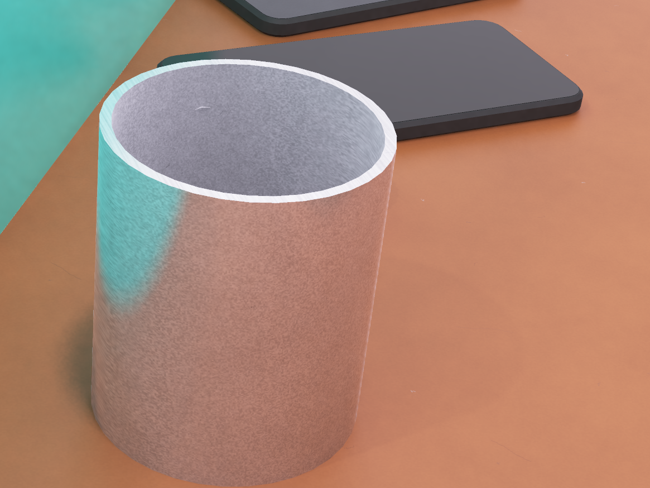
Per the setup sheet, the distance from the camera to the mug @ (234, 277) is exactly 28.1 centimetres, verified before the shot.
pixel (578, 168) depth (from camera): 43.8 centimetres
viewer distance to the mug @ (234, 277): 28.1 centimetres
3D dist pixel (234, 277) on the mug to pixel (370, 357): 7.7 centimetres
